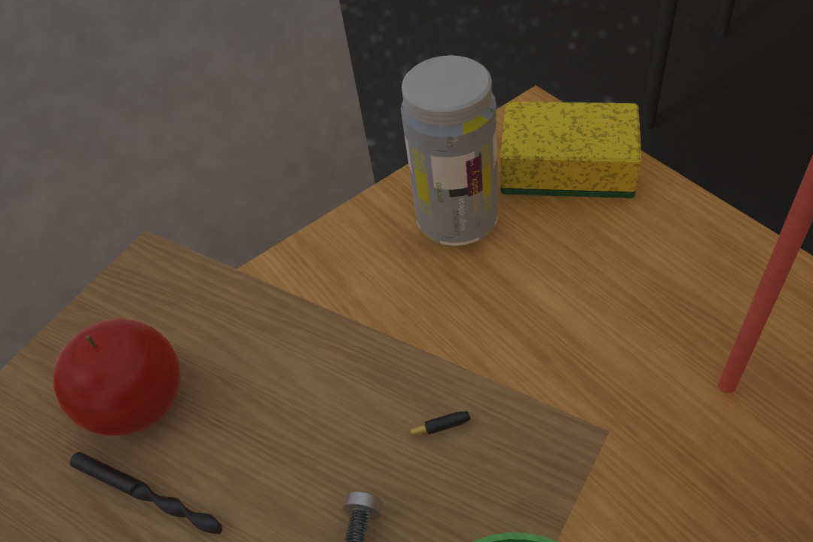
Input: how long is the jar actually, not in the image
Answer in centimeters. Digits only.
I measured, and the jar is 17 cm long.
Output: 17
